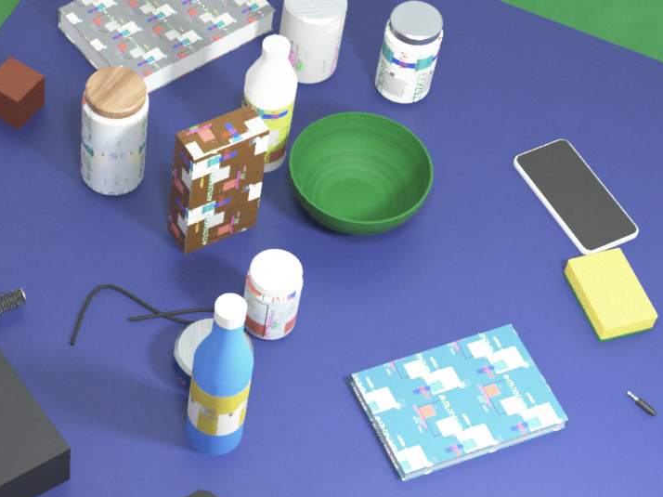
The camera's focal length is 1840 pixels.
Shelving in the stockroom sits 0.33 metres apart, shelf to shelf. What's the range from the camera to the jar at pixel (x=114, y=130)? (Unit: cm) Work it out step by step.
Physical size: about 7.1 cm
Opposite edges: (81, 129), (145, 131)
Size in the image = sqrt((145 - 81)^2 + (131 - 129)^2) = 64 px
Depth = focal length * physical size / size in the image = 1840 * 7.1 / 64 = 204.1 cm
